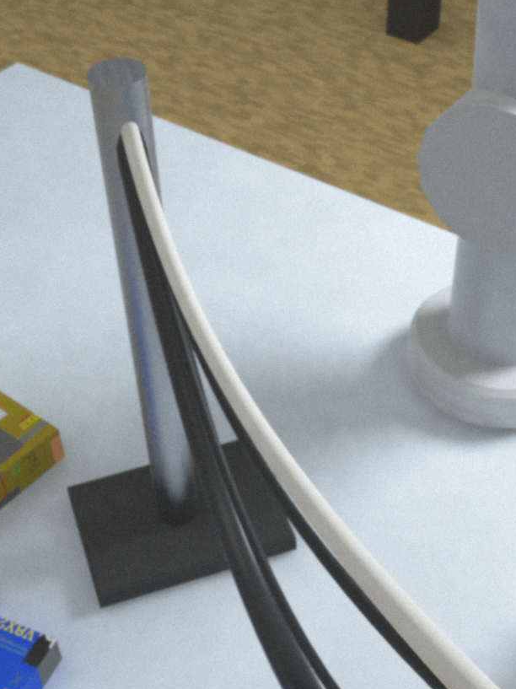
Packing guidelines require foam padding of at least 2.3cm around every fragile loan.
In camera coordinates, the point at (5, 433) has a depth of 67.4cm.
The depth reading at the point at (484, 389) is 67.8cm.
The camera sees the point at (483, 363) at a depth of 69.4cm.
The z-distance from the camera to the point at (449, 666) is 21.6cm.
